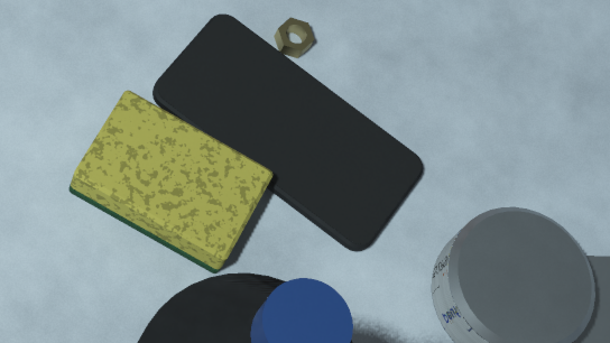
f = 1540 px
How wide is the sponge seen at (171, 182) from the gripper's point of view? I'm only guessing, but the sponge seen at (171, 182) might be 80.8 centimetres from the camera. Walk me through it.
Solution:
Distance from the camera: about 82.3 cm
Edge pixels: (140, 232), (198, 130)
Apparent size = sqrt((198 - 140)^2 + (232 - 130)^2) = 117 px
Physical size = distance from the camera * apparent size / focal length = 82.3 * 117 / 1540 = 6.3 cm
